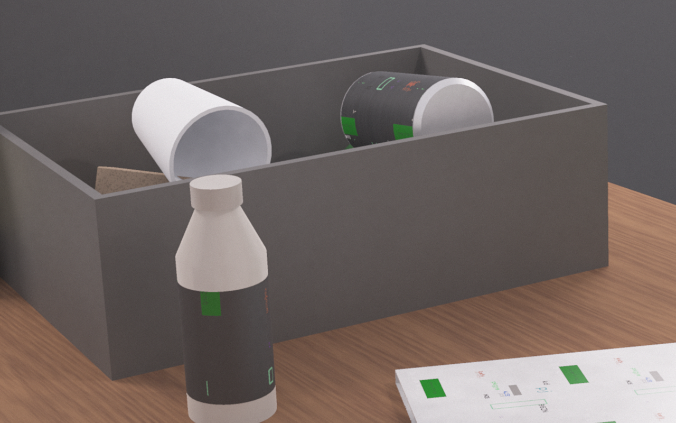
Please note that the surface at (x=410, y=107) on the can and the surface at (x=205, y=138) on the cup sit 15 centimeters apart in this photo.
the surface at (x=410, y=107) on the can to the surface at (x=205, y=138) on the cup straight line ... 15 centimeters.
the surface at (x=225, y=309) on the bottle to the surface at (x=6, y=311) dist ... 29 centimeters.
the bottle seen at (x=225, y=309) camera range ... 102 centimeters.
